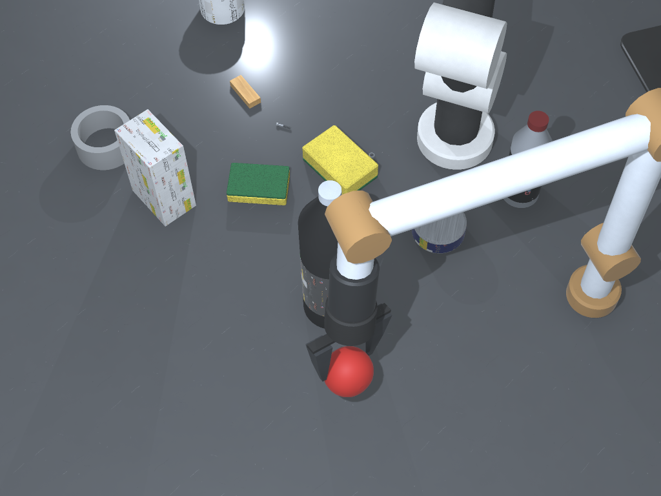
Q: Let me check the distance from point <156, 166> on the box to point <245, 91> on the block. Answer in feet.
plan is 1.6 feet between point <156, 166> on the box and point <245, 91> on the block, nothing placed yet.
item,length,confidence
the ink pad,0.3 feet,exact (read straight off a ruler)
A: 1 foot
